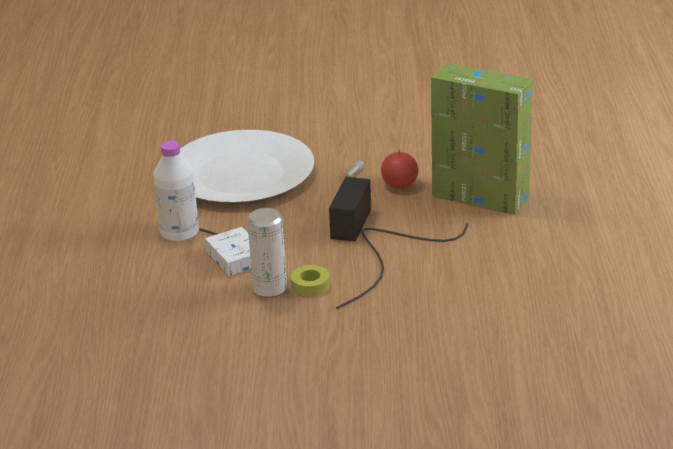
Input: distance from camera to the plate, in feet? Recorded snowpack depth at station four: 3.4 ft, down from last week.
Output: Around 9 ft.
